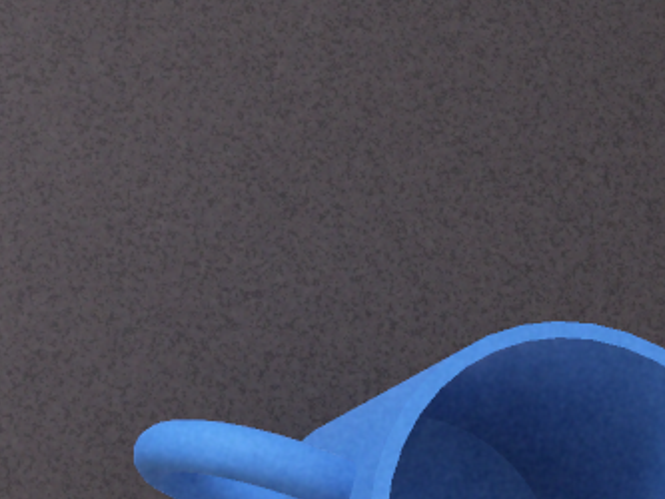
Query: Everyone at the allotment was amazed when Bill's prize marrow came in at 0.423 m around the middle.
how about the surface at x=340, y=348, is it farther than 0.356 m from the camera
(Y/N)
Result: N.
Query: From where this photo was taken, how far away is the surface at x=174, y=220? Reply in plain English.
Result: The camera sees the surface at x=174, y=220 at a depth of 0.291 m.
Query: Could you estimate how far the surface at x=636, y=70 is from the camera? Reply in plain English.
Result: The z-distance from the camera to the surface at x=636, y=70 is 0.348 m.
